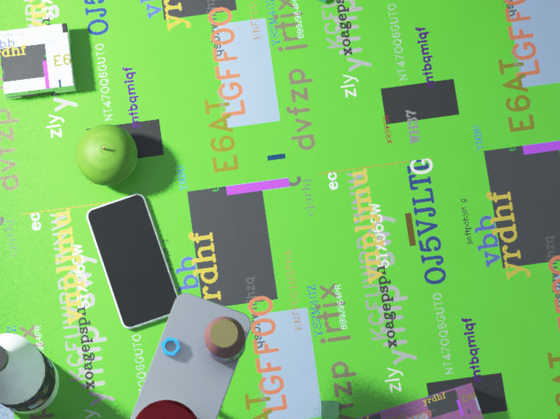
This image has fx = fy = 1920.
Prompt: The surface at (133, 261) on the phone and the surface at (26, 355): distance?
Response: 26 cm

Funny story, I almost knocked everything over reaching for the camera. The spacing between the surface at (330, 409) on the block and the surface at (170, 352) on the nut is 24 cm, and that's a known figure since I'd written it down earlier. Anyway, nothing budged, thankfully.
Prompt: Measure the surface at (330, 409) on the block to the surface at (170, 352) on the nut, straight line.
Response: 24 cm

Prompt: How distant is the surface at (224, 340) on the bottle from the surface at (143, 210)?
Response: 33 cm

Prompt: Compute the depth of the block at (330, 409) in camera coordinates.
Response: 232 cm

